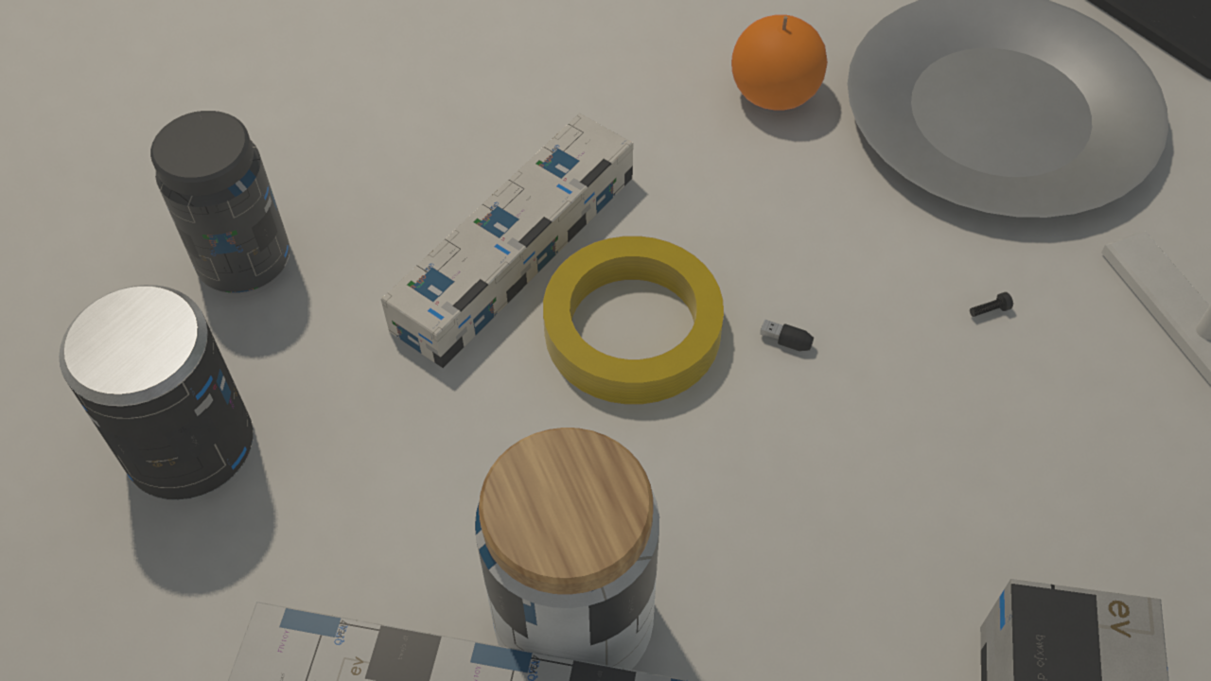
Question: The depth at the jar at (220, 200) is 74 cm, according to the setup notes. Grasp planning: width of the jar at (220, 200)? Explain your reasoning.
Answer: Depth = 74.0 cm (from the question)
Edges: (174, 221), (268, 180)
Span in the image = sqrt((268 - 174)^2 + (221 - 180)^2) = 103 px
Focal length: about 1280 px
Real span = depth * span in the image / focal length = 74.0 * 103 / 1280 = 6.0 cm
